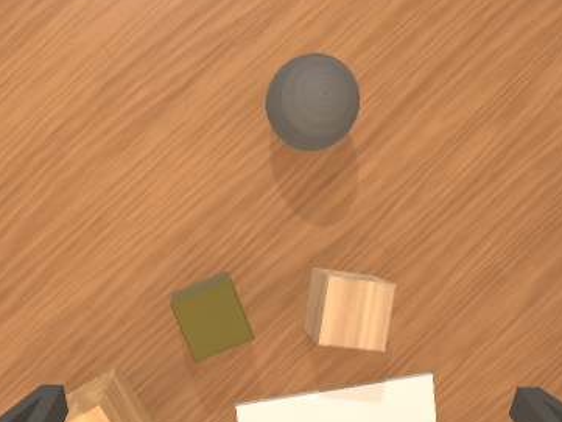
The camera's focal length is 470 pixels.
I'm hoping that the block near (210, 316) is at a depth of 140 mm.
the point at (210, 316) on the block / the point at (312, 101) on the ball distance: 78 mm.
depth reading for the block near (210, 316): 158 mm.
